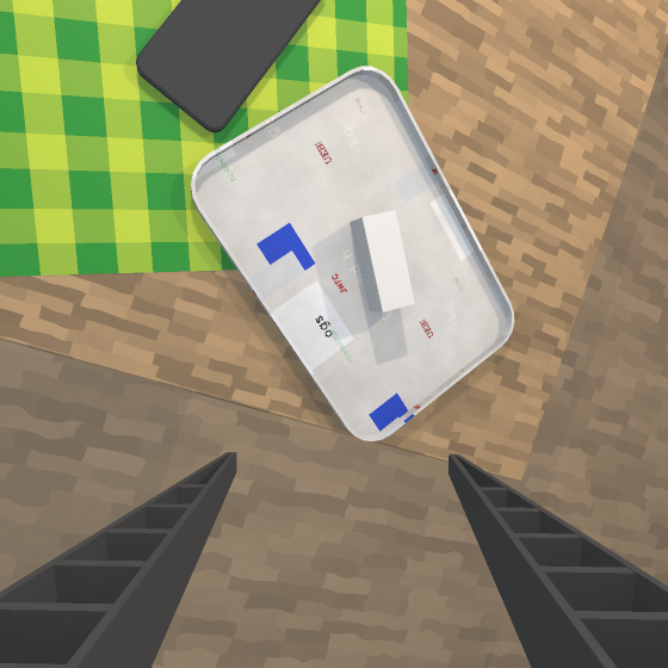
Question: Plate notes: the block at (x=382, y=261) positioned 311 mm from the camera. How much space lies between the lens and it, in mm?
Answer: 311 mm

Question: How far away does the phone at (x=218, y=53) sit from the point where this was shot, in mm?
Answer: 288 mm

